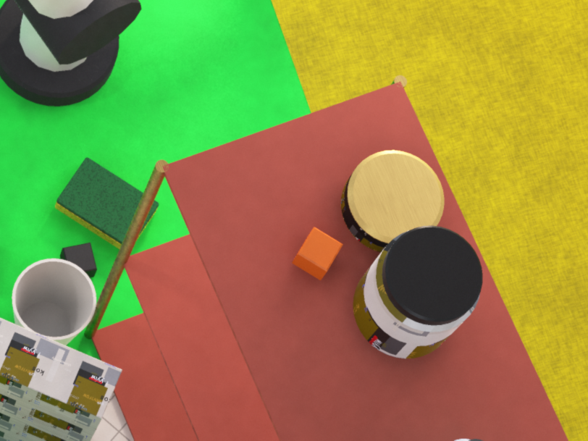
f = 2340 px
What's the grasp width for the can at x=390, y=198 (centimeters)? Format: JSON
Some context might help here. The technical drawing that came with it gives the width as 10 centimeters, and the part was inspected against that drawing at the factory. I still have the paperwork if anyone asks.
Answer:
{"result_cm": 10}
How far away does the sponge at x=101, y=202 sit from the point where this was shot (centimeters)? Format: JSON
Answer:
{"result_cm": 286}
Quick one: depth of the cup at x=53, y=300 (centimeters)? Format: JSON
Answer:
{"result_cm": 283}
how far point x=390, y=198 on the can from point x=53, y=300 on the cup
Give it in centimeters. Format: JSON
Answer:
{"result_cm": 70}
